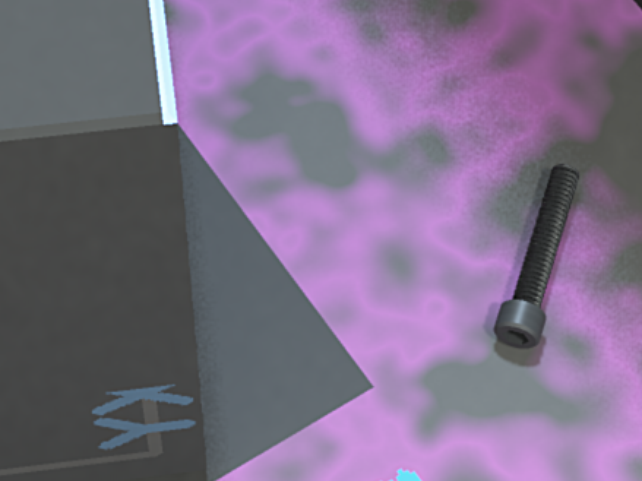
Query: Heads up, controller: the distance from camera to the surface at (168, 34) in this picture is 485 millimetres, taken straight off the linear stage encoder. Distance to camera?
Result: 485 millimetres
